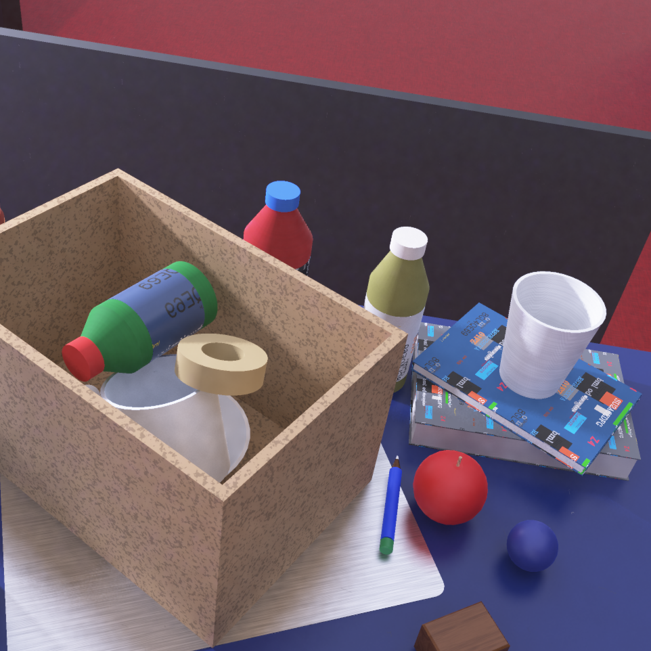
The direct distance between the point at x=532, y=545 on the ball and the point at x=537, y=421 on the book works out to 128 mm.
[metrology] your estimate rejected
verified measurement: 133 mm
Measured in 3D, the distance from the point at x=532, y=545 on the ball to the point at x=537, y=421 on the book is 133 mm.
